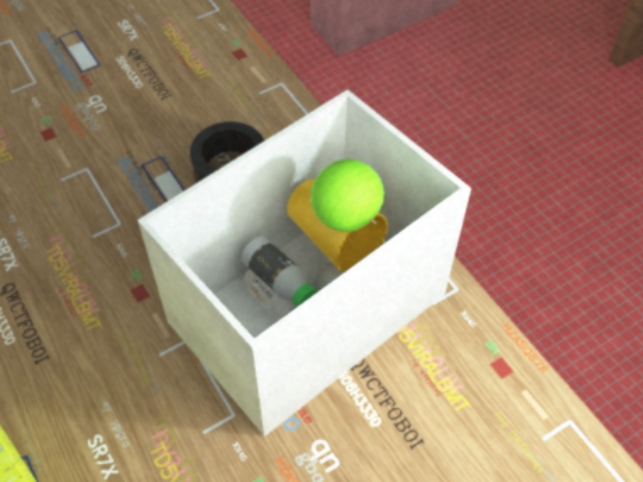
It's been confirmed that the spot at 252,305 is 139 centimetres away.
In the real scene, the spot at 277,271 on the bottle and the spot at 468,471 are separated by 42 centimetres, point to point.
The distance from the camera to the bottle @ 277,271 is 129 centimetres.
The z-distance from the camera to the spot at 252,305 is 139 centimetres.
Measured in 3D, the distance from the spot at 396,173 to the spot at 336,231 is 14 centimetres.
